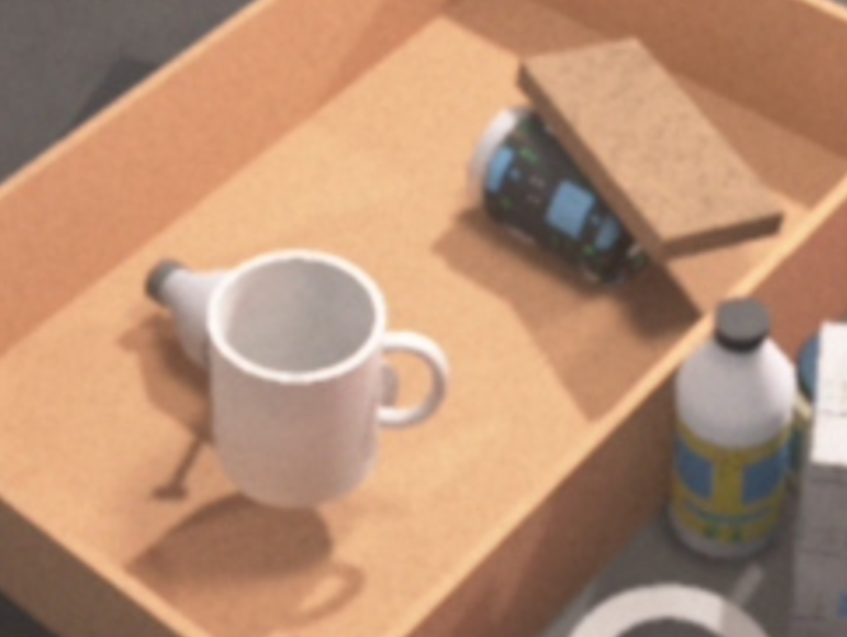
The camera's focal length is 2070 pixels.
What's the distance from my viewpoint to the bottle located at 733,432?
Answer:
110.3 cm
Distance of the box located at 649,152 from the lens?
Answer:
126.7 cm
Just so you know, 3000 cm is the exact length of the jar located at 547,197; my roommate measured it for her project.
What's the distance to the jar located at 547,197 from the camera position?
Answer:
129.2 cm
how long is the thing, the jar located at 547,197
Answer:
3000 cm can't be right. It looks like about 12.7 cm.
